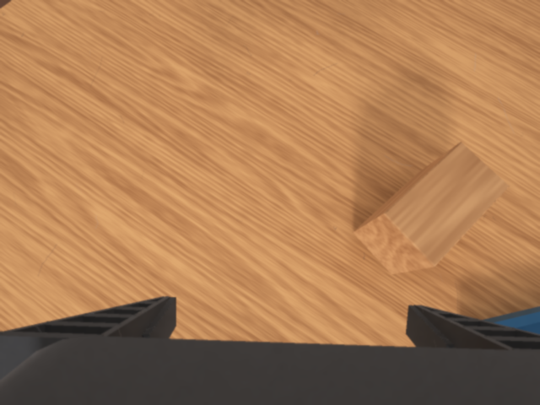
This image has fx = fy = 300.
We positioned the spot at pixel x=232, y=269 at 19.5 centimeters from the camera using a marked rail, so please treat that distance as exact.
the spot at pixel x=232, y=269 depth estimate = 19.5 centimeters.
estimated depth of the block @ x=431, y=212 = 16.5 centimeters.
